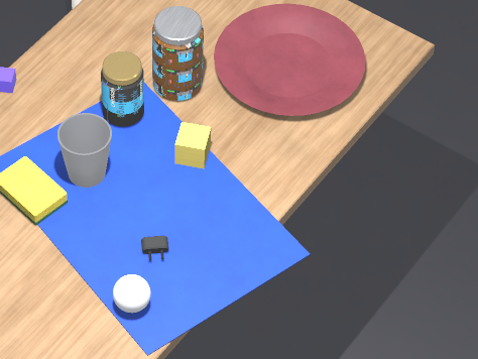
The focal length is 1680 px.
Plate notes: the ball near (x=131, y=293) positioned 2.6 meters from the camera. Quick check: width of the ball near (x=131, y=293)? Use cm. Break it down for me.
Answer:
Depth = 260.0 cm (as stated)
Endpoints: (113, 293), (150, 293)
Size in the image = 150 - 113 = 37 px
Real size = depth * size in the image / focal length = 260.0 * 37 / 1680 = 5.7 cm
